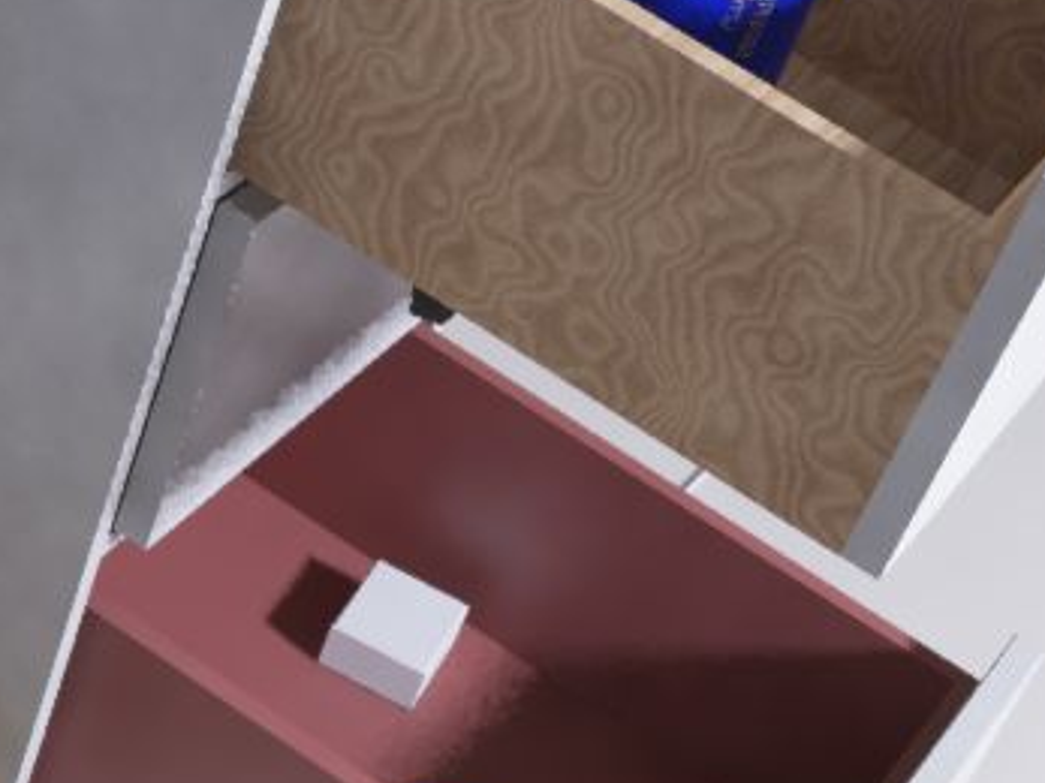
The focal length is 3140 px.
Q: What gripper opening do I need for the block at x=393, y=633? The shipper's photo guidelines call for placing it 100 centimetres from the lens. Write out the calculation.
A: Depth ≈ 112.1 cm
Endpoints: (344, 608), (440, 659)
Size in pixels = √((440 − 344)² + (659 − 608)²) = 109 px
True size = depth × size in pixels / focal length = 112.1 × 109 / 3140 = 3.9 cm
